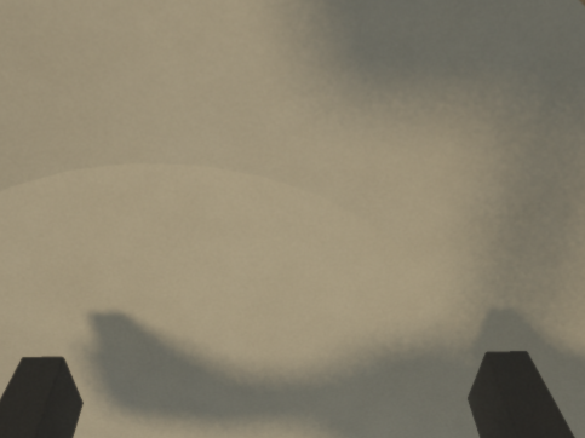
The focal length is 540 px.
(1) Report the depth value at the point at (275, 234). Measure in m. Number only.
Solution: 0.117
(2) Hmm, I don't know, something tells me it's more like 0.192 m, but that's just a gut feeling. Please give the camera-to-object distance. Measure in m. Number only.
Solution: 0.117
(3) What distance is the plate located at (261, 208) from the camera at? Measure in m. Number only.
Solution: 0.112
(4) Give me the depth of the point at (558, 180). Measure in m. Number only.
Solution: 0.1
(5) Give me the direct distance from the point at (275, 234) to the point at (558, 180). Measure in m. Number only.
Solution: 0.056
